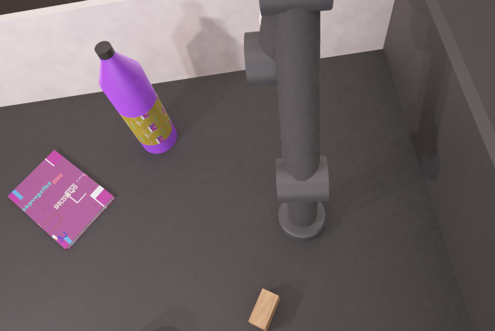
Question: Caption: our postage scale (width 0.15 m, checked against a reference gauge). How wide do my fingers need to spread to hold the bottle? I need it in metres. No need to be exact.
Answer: The width of the bottle is 0.09 m.

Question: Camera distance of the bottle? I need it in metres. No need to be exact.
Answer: The bottle has a depth from the camera of 0.78 m.

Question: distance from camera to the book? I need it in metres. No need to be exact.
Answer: The depth of the book is 0.92 m.

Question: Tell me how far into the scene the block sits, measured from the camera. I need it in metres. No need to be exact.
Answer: Relative to the camera, the block sits at a depth of 0.73 m.

